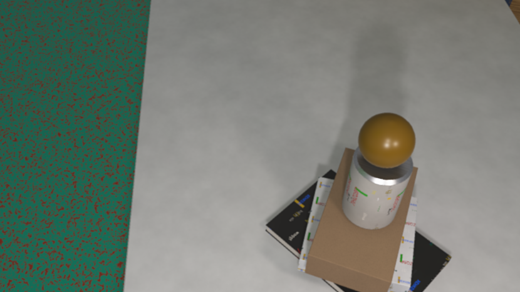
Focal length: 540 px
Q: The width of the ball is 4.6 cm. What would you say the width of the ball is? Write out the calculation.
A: Real span = 4.6 cm (as stated)
Answer: 4.6 cm
